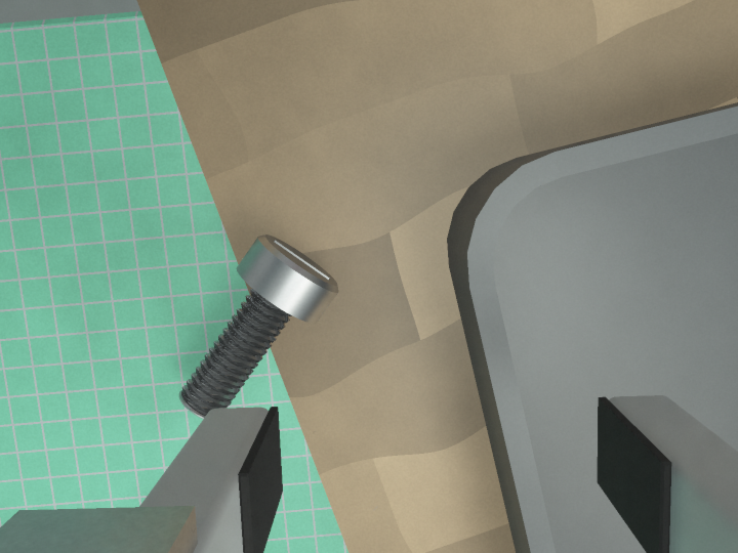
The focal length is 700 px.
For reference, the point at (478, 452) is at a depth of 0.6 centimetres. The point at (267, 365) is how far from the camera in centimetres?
~23.9 centimetres
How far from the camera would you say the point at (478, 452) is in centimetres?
It looks closer to 24.3 centimetres, so I'd double-check that 0.6 centimetres.
